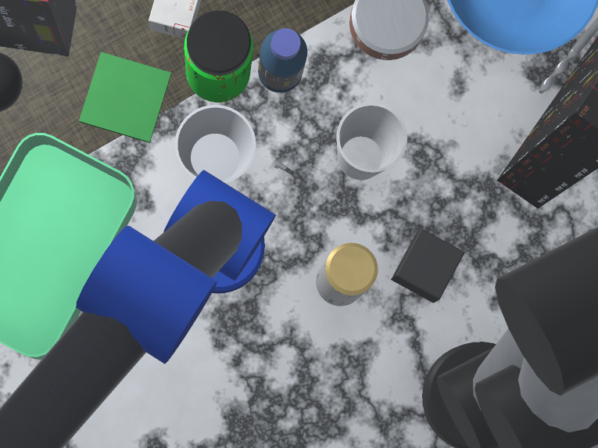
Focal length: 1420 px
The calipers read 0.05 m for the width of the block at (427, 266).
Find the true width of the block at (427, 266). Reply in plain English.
0.05 m
